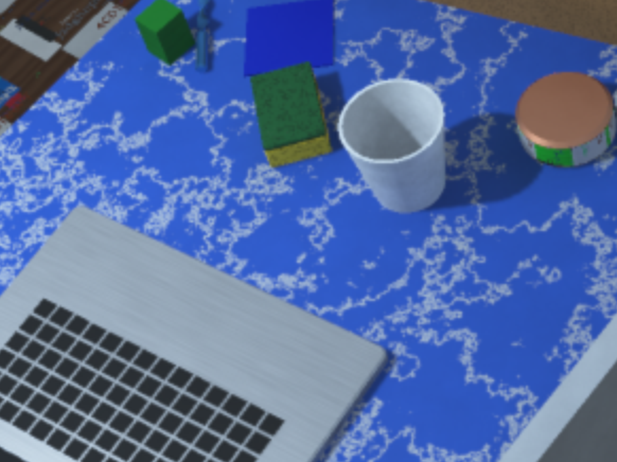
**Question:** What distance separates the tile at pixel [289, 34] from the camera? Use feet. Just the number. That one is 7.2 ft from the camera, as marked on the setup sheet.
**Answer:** 7.2

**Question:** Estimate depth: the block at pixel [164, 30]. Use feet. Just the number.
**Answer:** 7.1

